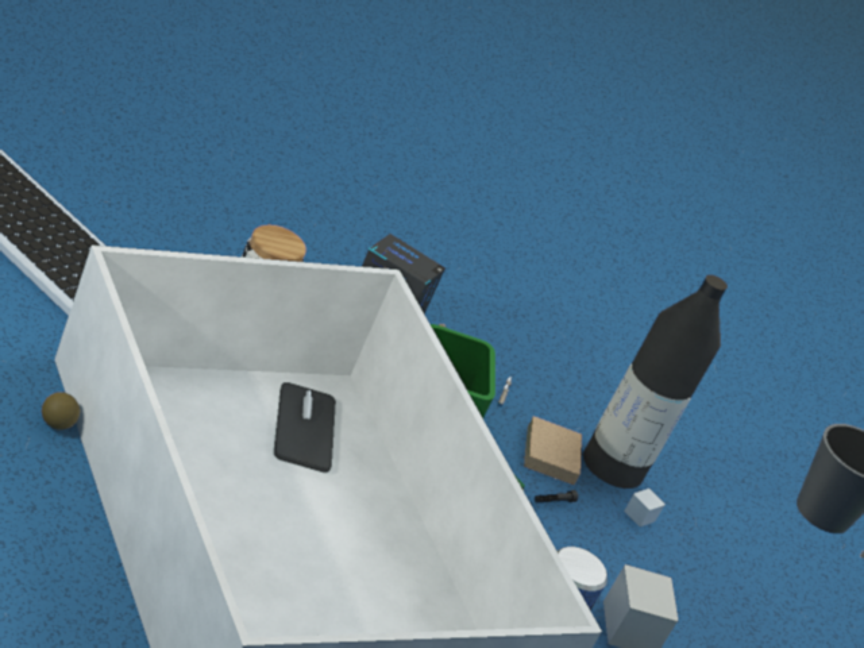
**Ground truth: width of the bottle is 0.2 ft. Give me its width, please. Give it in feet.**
Width-wise, the bottle comes in at 0.2 ft.

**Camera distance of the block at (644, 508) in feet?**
The block at (644, 508) has a depth from the camera of 5.5 ft.

